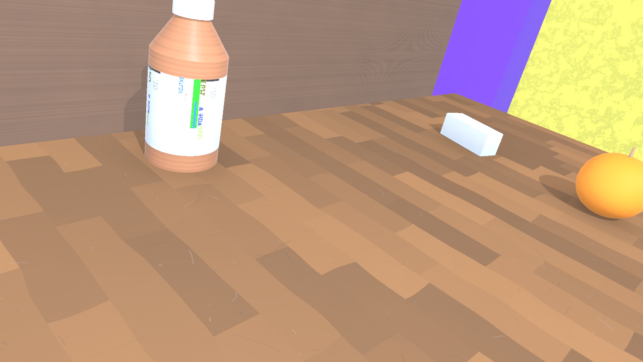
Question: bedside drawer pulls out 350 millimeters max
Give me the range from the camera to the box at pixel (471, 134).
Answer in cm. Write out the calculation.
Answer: True size: about 3.6 cm
Edges: (464, 147), (477, 121)
Apparent size = sqrt((477 - 464)^2 + (147 - 121)^2) = 29 px
Focal length: about 470 px
Depth = focal length * true size / apparent size = 470 * 3.6 / 29 = 58.3 cm
